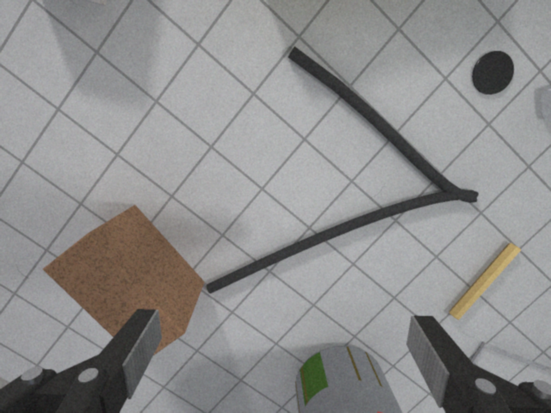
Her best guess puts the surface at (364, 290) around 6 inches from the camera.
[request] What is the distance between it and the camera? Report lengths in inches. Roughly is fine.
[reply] 9
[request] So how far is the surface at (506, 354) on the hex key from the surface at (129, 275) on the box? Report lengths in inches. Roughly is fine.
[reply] 11
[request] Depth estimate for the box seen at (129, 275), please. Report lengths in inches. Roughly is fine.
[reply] 6
